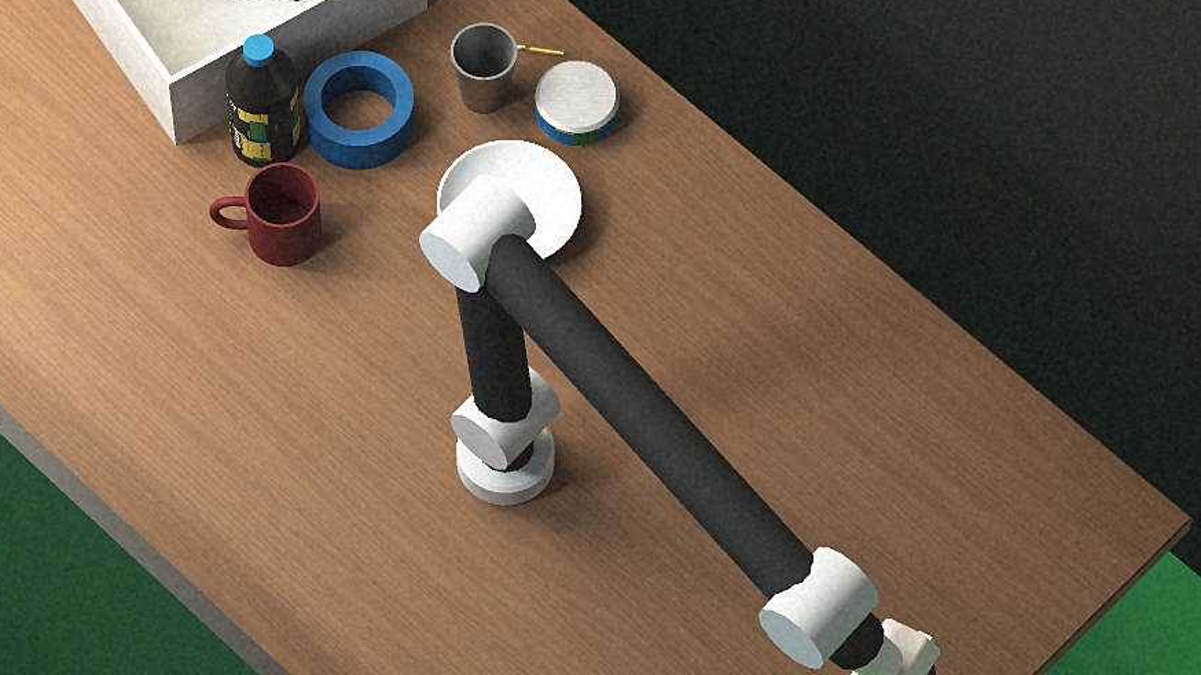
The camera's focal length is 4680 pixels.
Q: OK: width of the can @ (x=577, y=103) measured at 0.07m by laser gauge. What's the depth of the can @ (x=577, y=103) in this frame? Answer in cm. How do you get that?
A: True size = 7.0 cm (your figure)
Endpoints: (535, 103), (619, 103)
Size in pixels = 619 - 535 = 84 px
Distance = focal length × true size / size in pixels = 4680 × 7.0 / 84 = 390.0 cm
